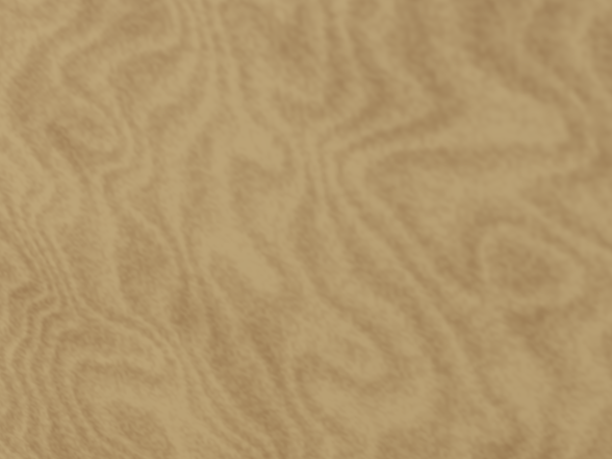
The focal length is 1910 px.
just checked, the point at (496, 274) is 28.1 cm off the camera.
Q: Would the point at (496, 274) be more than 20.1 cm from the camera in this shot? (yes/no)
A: Yes.
